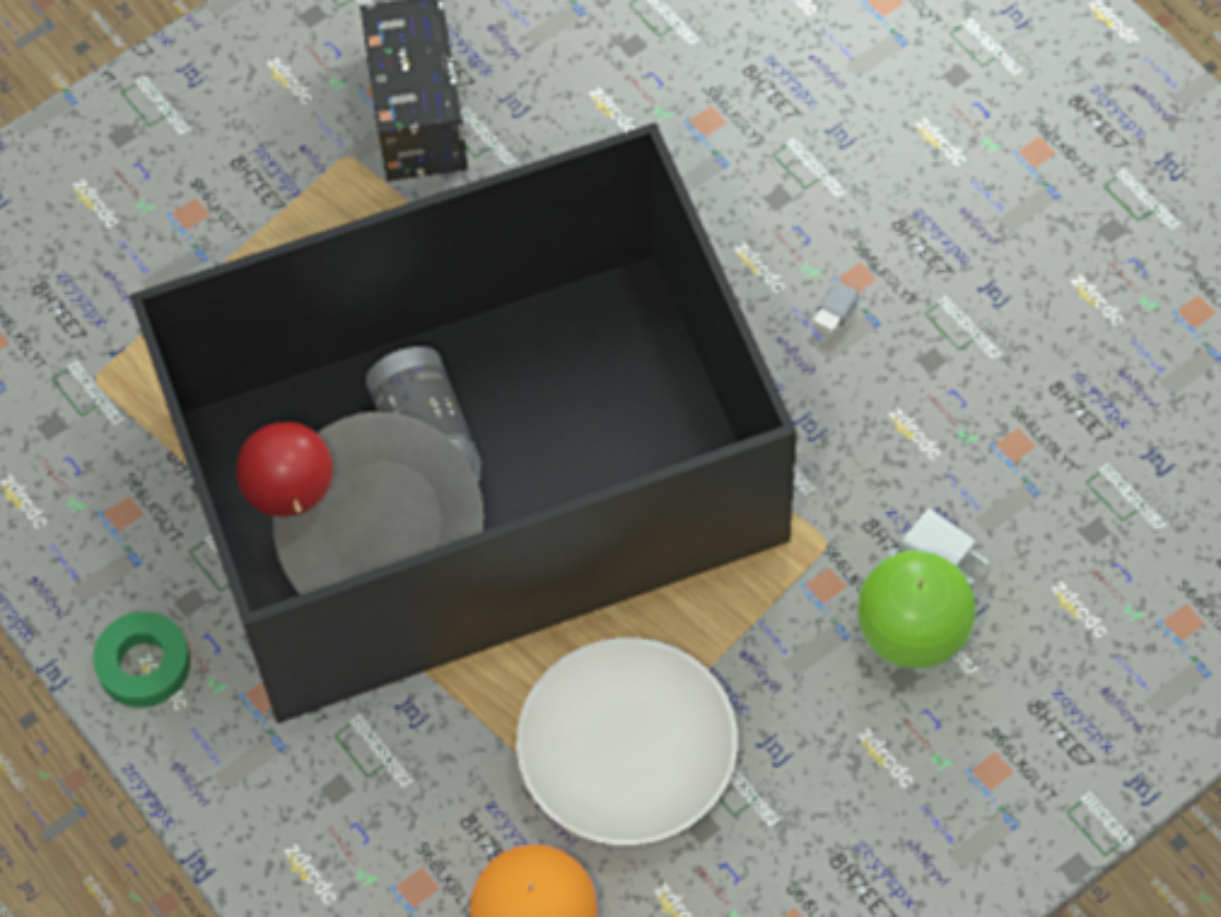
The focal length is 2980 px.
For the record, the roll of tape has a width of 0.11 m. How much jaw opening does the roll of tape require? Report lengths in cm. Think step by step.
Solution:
Actual span ≈ 11.0 cm (as stated)
There's nothing to calculate: the width is 11.0 cm.
